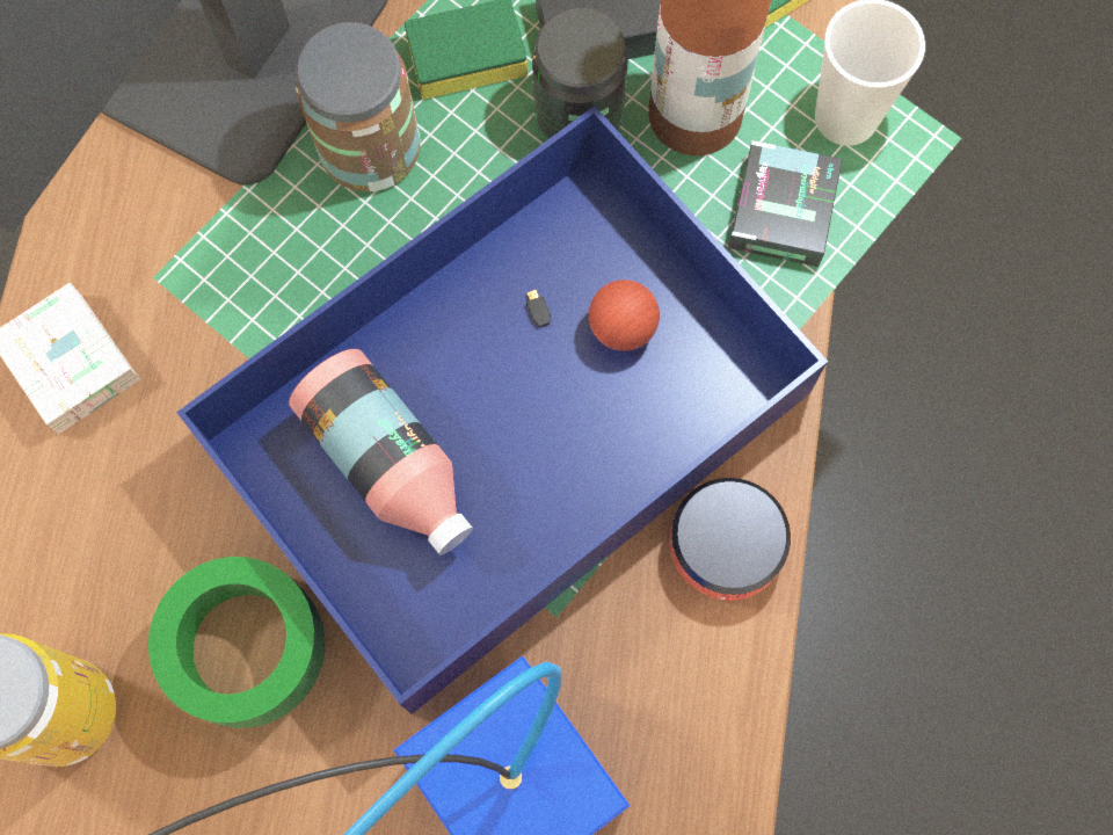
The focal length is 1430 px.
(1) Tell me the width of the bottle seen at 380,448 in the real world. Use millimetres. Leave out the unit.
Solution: 65
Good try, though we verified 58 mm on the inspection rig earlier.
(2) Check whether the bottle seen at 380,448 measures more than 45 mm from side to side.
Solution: yep
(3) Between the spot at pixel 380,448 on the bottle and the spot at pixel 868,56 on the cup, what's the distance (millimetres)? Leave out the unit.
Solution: 434
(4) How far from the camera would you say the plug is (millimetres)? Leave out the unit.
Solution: 982
